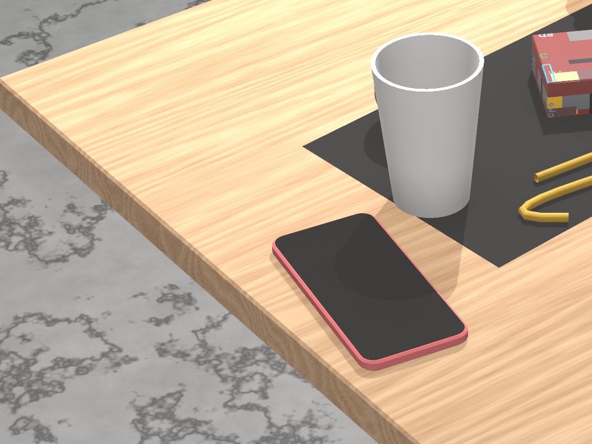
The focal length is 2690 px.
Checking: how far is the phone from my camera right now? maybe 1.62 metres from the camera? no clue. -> 1.77 metres
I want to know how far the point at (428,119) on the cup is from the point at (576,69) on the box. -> 0.19 metres
